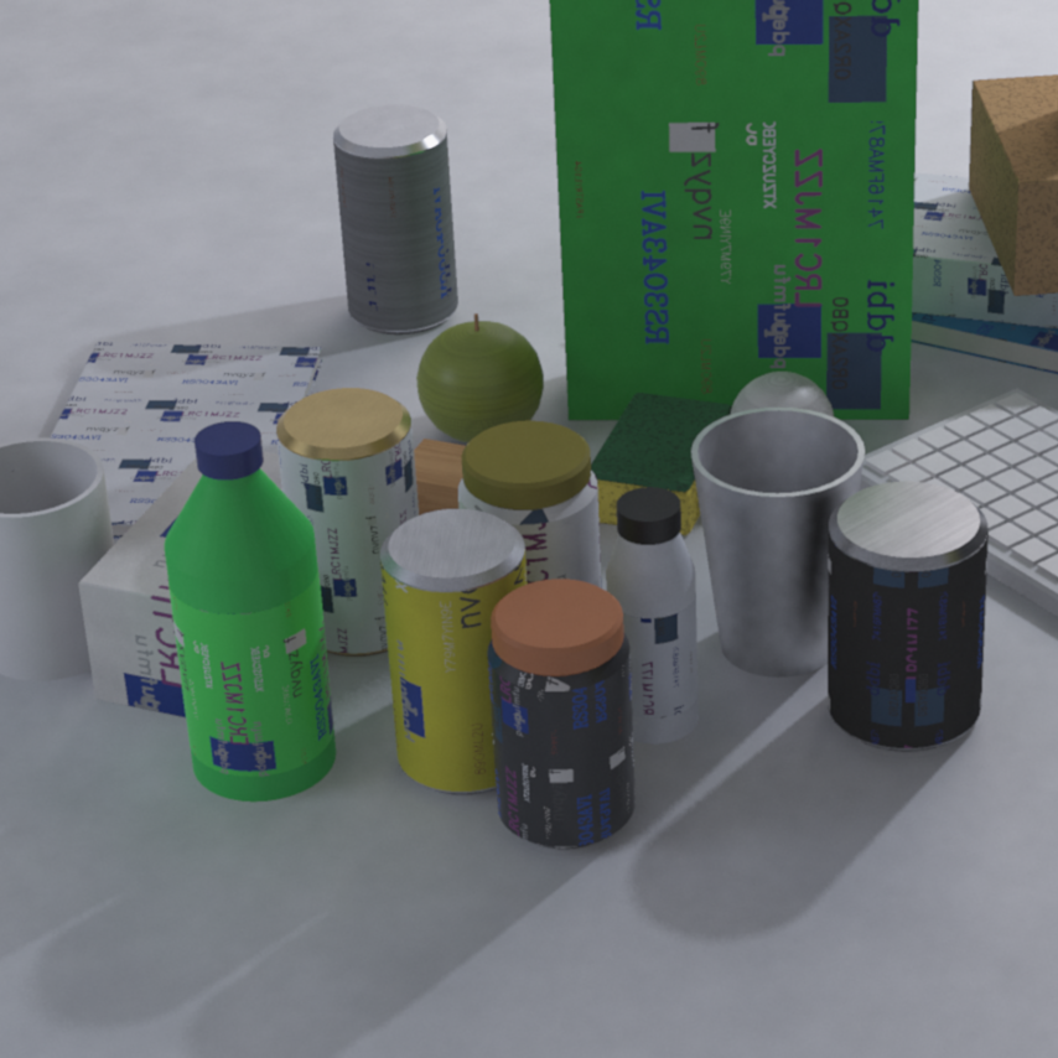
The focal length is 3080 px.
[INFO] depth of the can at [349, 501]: 1.49 m.
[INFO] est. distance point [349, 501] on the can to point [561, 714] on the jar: 0.19 m.
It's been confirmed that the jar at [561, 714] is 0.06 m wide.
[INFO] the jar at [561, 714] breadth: 0.06 m.
